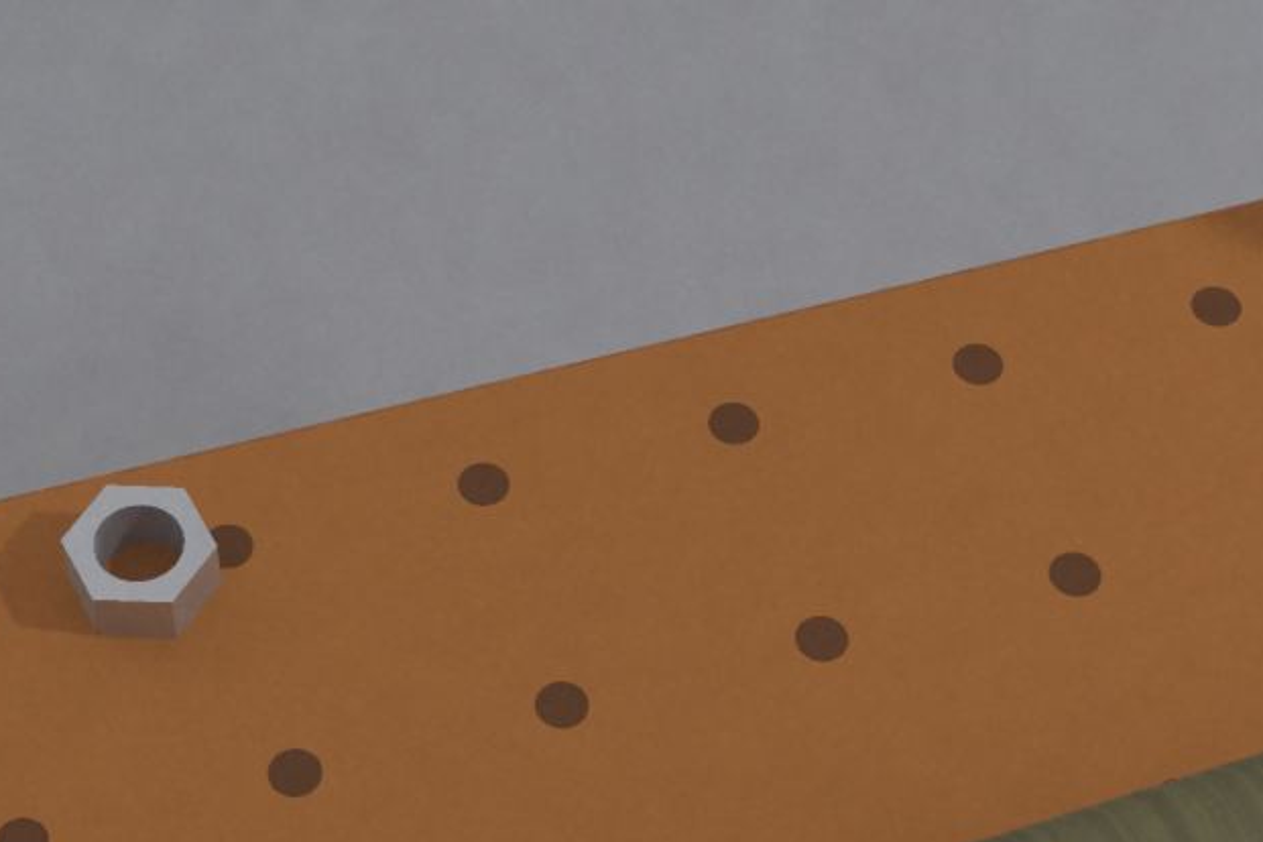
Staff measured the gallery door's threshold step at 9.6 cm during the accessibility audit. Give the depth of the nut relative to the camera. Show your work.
Physical size ~ 2.1 cm
Edge pixels: (66, 562), (218, 562)
Size in pixels = 218 - 66 = 152 px
Focal length ~ 3150 px
Distance = focal length * physical size / size in pixels = 3150 * 2.1 / 152 = 43.5 cm
